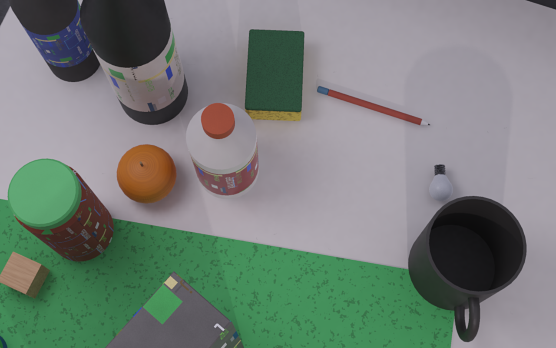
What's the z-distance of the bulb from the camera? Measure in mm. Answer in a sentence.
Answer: I'd estimate 847 mm.
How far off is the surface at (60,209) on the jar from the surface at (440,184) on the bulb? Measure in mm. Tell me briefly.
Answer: Roughly 383 mm in a straight line.
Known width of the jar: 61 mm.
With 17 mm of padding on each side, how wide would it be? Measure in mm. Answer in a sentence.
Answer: That comes to 95 mm.
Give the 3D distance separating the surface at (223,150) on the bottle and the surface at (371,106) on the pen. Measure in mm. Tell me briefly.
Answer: Straight line: 197 mm.
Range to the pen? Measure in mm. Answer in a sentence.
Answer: That's 832 mm.
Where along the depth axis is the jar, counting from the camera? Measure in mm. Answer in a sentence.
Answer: It's 660 mm away.
